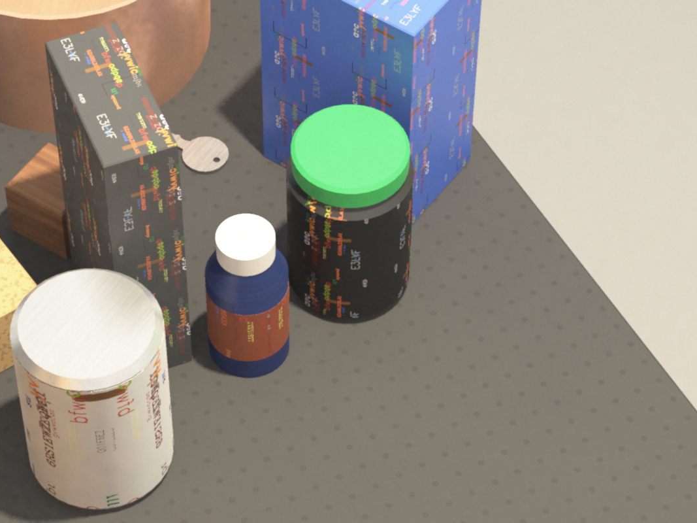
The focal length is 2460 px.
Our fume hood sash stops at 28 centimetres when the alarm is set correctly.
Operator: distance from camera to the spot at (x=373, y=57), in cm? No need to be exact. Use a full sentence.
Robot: The camera depth at the spot at (x=373, y=57) is 127 centimetres.
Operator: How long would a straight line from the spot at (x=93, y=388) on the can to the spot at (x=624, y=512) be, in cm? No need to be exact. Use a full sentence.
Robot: As the crow flies, the spot at (x=93, y=388) on the can to the spot at (x=624, y=512) is 28 centimetres.
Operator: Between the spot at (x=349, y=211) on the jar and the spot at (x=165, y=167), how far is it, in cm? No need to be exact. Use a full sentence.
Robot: As the crow flies, the spot at (x=349, y=211) on the jar to the spot at (x=165, y=167) is 12 centimetres.
